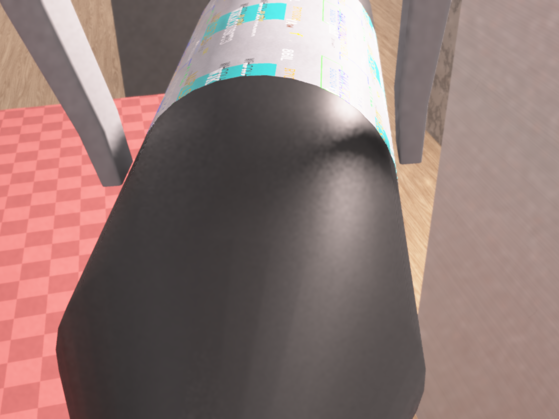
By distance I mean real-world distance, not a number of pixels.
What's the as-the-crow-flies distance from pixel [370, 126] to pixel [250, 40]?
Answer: 5.2 centimeters
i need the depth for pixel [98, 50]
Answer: 333.2 centimeters
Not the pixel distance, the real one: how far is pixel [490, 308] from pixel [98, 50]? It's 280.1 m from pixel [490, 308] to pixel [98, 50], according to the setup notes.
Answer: About 280.1 centimeters, going by the photo. Is 280.1 m a typo?
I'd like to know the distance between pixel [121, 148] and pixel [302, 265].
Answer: 10.4 centimeters
